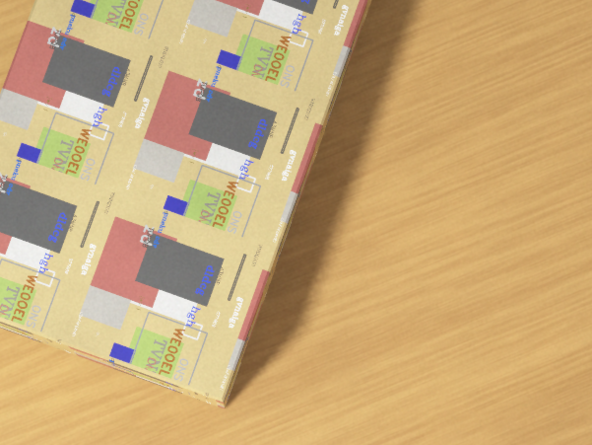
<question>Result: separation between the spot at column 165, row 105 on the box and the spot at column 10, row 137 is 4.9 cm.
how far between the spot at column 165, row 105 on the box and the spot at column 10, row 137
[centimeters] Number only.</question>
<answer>4.9</answer>
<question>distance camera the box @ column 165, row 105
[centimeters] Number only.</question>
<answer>93.5</answer>
